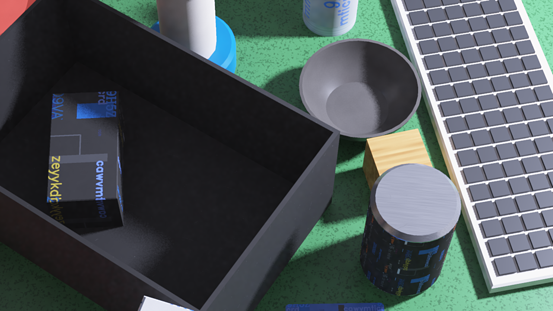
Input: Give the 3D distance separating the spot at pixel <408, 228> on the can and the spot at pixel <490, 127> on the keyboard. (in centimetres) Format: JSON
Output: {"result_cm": 21.4}
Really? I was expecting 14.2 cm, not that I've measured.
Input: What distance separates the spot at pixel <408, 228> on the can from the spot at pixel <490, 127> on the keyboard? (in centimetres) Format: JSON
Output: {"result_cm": 21.4}
